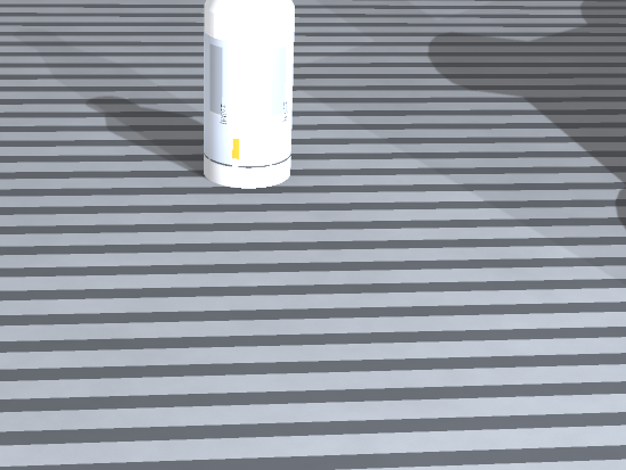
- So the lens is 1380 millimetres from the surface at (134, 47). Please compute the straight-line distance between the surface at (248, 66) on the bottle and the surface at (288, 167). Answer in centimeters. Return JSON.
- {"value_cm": 8.8}
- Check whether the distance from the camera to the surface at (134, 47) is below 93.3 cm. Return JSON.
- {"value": false}
